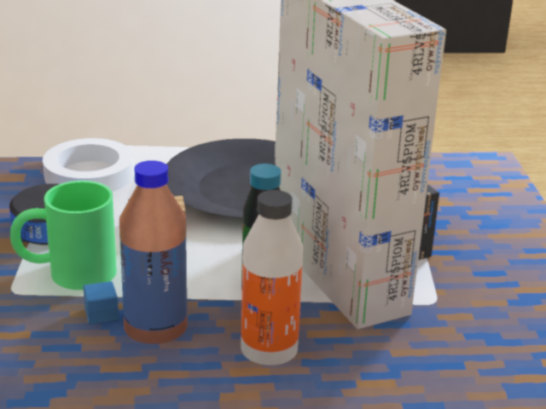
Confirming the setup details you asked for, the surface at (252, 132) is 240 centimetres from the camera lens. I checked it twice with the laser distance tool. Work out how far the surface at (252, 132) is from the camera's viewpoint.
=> 240 centimetres
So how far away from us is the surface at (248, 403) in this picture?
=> 79.8 centimetres
